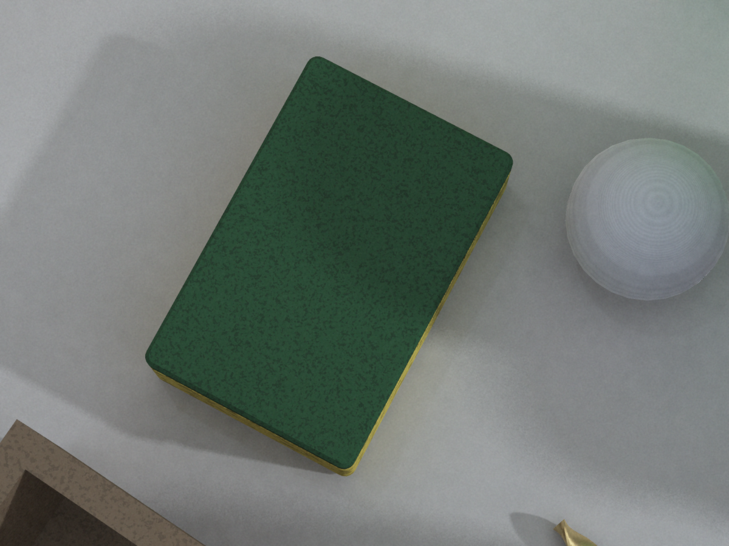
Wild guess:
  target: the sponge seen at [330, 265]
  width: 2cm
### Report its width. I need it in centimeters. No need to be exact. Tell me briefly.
Width-wise, the sponge seen at [330, 265] comes in at 6cm.

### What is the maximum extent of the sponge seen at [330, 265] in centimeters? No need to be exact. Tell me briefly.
The span of the sponge seen at [330, 265] along its longest direction is 9cm.

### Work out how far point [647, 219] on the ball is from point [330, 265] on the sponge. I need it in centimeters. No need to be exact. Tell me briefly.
The straight-line distance between point [647, 219] on the ball and point [330, 265] on the sponge is 8cm.

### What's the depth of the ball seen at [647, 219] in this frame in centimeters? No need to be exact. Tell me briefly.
The camera sees the ball seen at [647, 219] at a depth of 54cm.

